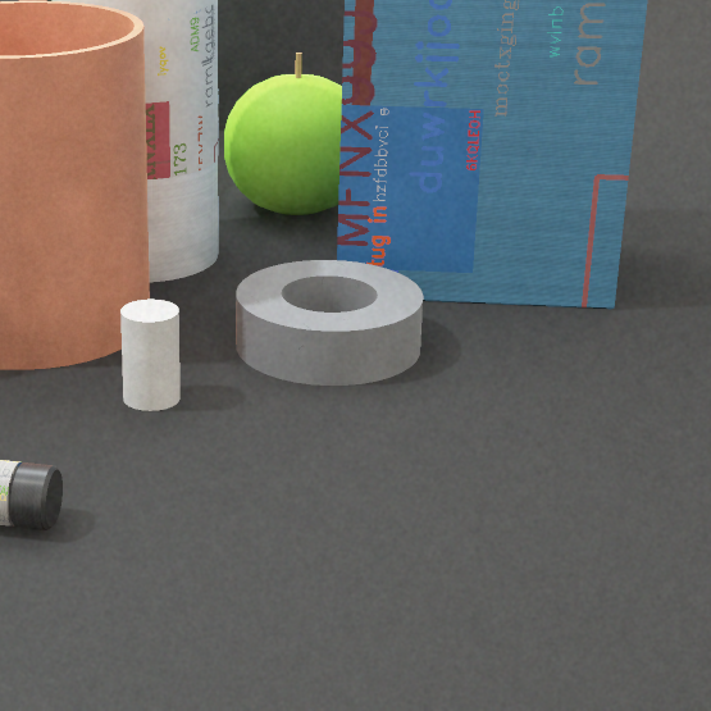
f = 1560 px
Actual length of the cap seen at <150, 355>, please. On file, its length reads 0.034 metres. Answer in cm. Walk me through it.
Real size = 3.4 cm (your figure)
There's nothing to calculate: the length is 3.4 cm.
